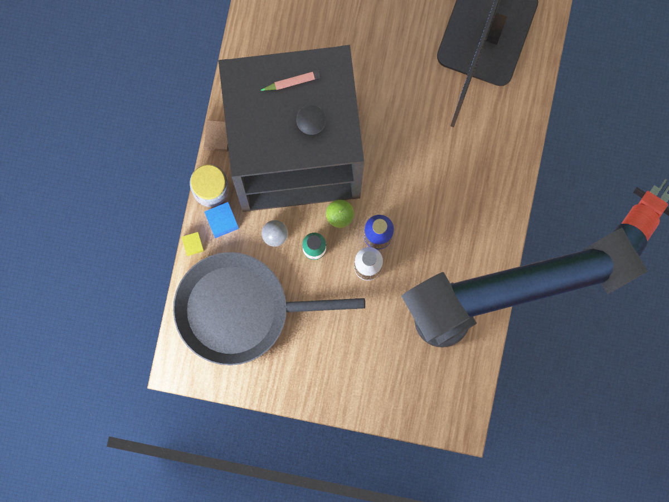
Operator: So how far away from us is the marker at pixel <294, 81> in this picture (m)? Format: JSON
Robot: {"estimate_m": 3.93}
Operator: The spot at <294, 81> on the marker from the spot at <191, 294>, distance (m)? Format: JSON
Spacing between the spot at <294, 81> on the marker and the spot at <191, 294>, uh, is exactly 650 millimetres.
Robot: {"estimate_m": 0.65}
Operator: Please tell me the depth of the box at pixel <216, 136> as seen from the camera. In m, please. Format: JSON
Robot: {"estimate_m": 4.28}
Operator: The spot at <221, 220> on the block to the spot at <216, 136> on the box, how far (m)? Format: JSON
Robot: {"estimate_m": 0.18}
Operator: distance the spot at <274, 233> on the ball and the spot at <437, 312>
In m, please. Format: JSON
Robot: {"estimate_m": 0.69}
